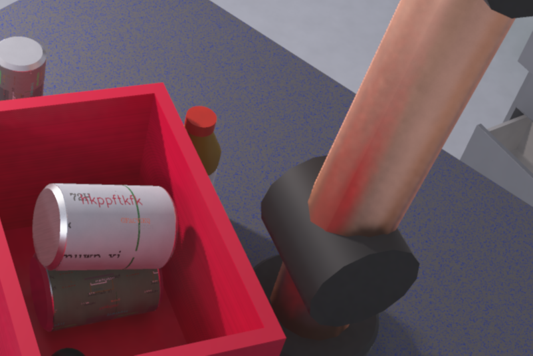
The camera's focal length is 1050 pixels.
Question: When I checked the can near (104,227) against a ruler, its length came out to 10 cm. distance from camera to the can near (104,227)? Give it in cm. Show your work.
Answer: Actual size = 10.0 cm (your figure)
Edge pixels: (32, 227), (177, 227)
Apparent size = 177 - 32 = 145 px
Distance from the camera = focal length * actual size / apparent size = 1050 * 10.0 / 145 = 72.4 cm
